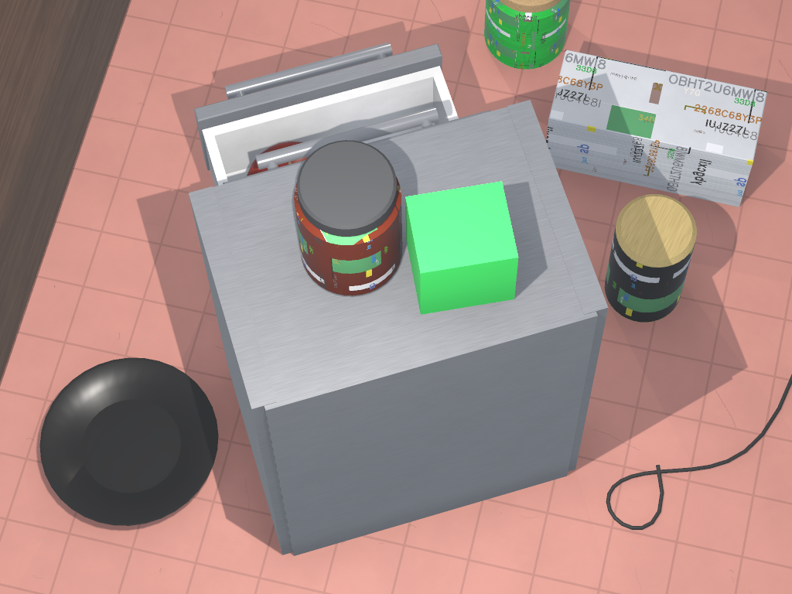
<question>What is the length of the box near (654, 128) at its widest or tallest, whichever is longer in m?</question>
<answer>0.17 meters.</answer>
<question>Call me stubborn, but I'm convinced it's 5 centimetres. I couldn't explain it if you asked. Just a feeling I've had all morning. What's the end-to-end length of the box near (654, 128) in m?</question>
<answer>0.17 meters.</answer>
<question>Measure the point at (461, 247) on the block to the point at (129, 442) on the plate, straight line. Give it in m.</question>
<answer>0.48 meters.</answer>
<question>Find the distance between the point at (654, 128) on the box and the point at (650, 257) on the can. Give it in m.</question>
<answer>0.14 meters.</answer>
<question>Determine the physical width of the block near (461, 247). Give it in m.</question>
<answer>0.07 meters.</answer>
